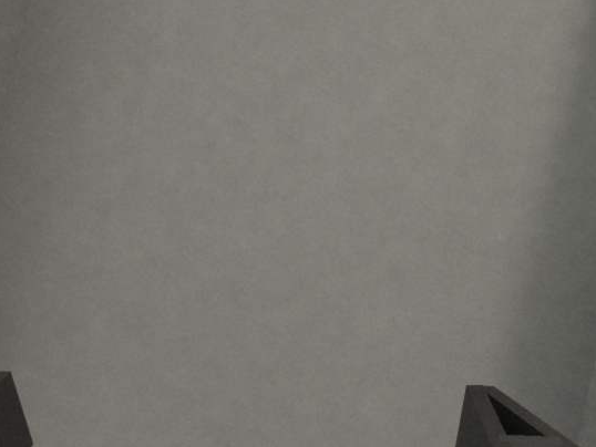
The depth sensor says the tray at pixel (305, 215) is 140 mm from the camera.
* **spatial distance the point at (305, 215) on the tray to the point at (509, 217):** 51 mm
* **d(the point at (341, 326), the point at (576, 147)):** 73 mm
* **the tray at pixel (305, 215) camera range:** 140 mm
